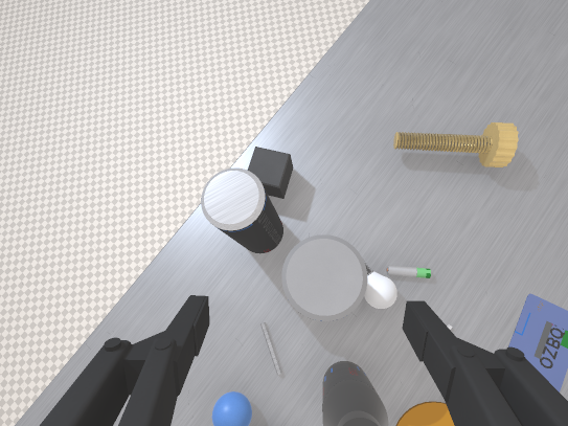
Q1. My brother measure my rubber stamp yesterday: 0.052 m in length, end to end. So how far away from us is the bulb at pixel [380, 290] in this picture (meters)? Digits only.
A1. 0.322

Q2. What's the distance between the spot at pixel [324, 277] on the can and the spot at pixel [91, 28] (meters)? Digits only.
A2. 2.11

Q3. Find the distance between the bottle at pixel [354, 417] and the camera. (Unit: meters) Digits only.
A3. 0.199

